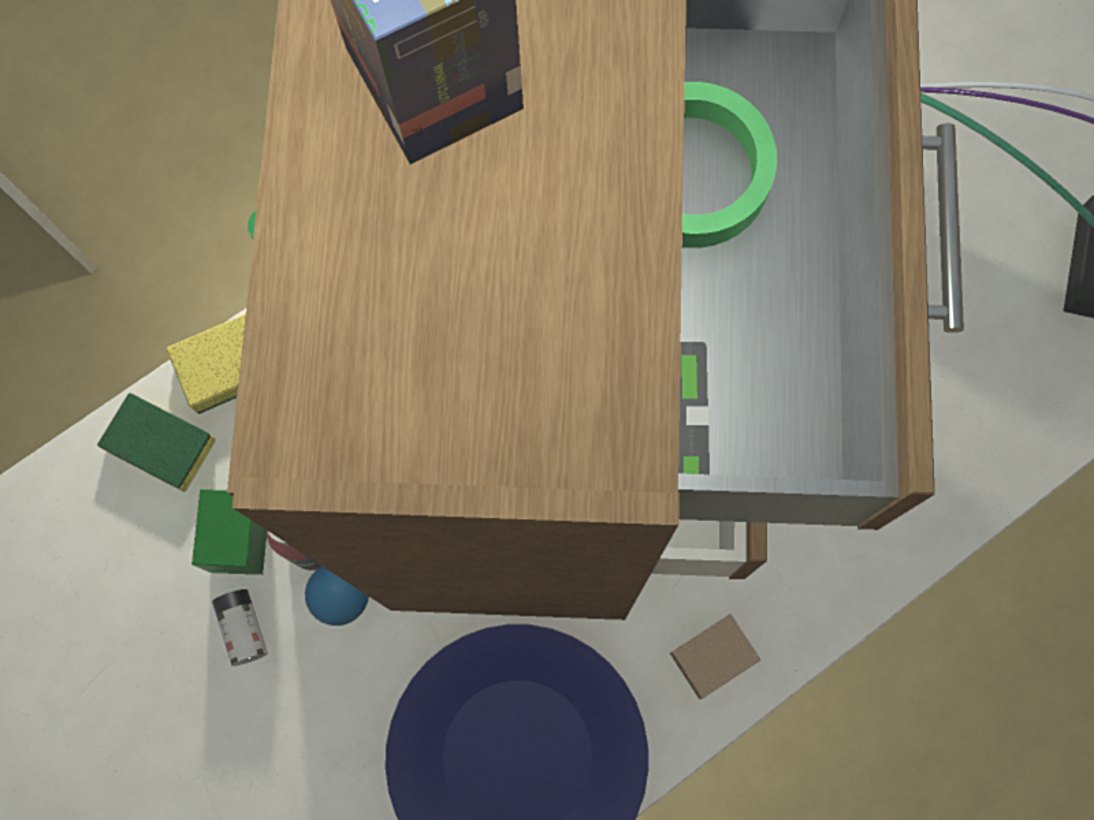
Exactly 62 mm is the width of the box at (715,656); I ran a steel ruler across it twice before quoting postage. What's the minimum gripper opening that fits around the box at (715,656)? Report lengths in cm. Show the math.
Physical span = 6.2 cm (from the question)
No estimate is needed, so the answer is 6.2 cm.
